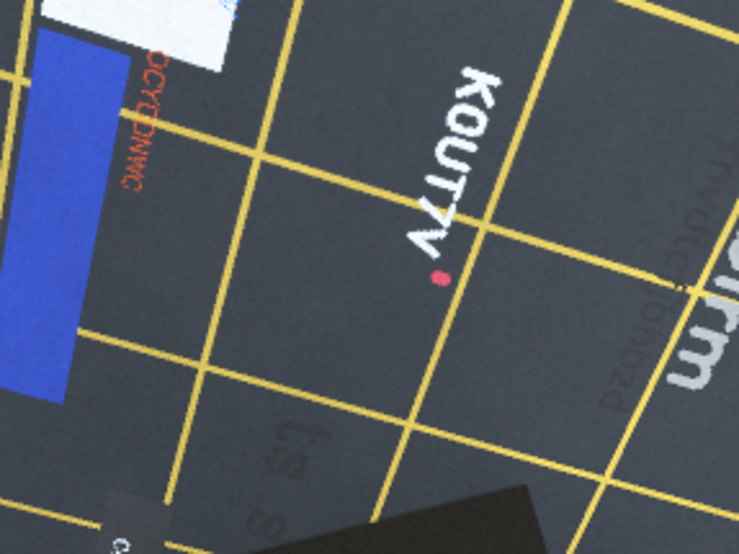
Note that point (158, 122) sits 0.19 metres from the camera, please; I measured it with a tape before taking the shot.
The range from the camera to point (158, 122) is 0.19 metres.
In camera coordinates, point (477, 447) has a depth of 0.212 metres.
